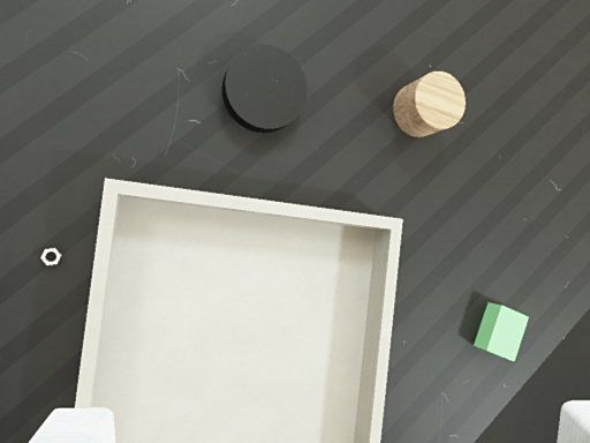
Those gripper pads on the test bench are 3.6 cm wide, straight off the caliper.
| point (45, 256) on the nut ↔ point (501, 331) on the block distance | 32.6 cm. |
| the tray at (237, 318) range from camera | 33.8 cm. |
